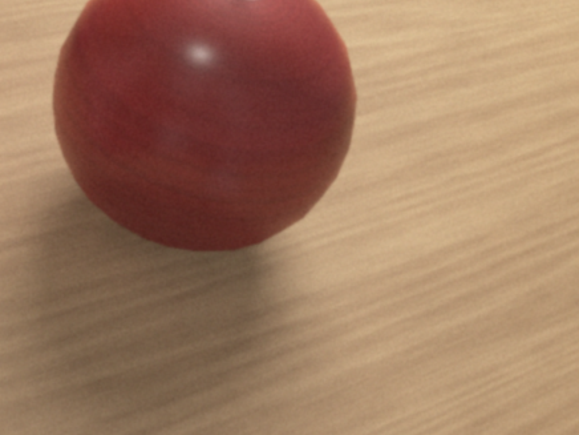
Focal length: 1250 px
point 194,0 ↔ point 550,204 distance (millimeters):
169
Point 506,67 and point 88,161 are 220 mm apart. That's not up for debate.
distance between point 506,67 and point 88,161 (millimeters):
220
